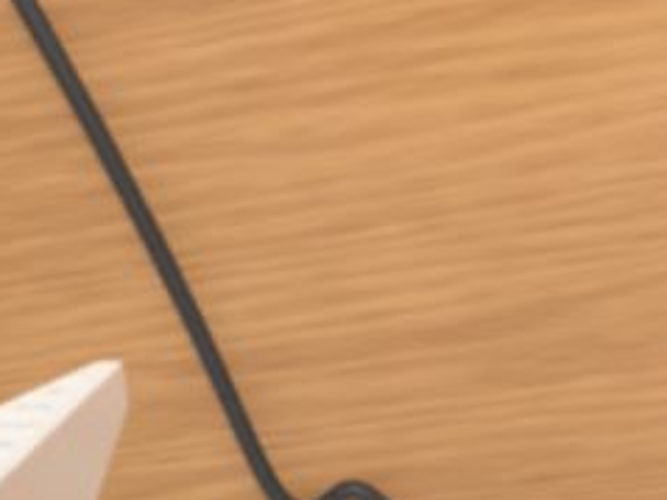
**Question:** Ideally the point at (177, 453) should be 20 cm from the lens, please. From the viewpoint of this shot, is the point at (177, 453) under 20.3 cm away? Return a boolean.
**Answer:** False

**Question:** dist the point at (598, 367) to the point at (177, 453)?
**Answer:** About 14.1 cm.

